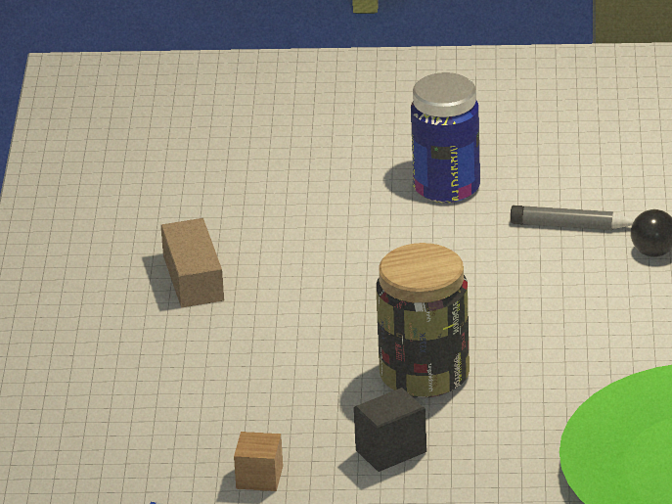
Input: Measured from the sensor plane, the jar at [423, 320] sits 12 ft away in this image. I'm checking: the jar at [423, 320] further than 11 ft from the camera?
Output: Yes
